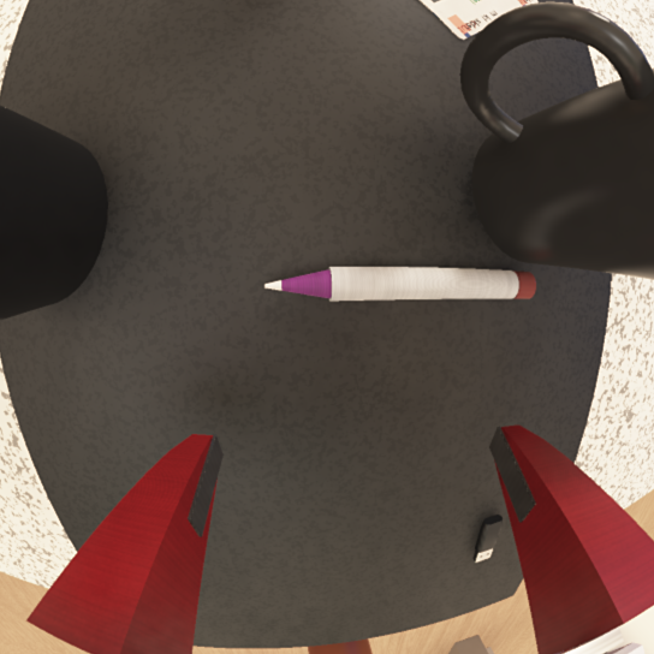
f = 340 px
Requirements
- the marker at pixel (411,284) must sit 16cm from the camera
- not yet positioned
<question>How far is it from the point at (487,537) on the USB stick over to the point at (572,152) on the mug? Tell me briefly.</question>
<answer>21.1cm or so.</answer>
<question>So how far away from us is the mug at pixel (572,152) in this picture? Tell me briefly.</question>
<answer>I'd say 7.2cm.</answer>
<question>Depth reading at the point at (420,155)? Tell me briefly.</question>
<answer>Depth: 12.5cm.</answer>
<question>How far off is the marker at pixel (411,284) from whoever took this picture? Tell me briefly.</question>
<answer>The marker at pixel (411,284) sits about 12.3cm away.</answer>
